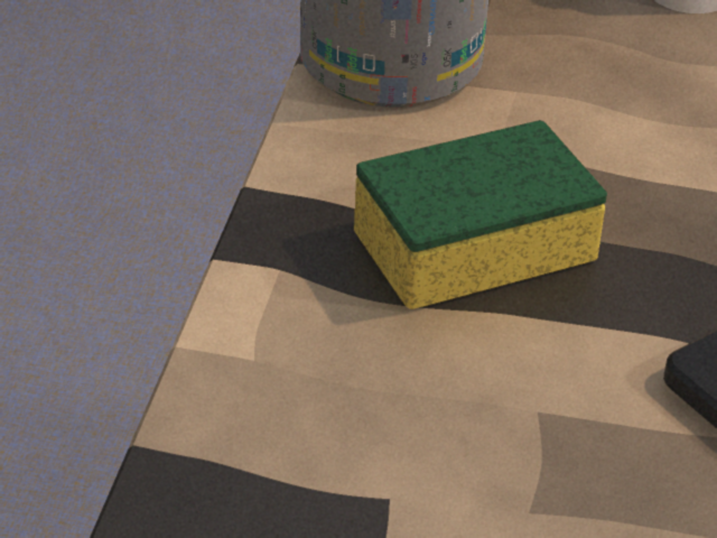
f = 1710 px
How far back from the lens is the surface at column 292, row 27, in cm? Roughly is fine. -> 225 centimeters
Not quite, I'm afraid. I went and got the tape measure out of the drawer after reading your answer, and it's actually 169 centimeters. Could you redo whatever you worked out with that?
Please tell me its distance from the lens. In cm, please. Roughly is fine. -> 169 centimeters
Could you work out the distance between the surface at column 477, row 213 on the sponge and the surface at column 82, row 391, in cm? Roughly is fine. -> 82 centimeters
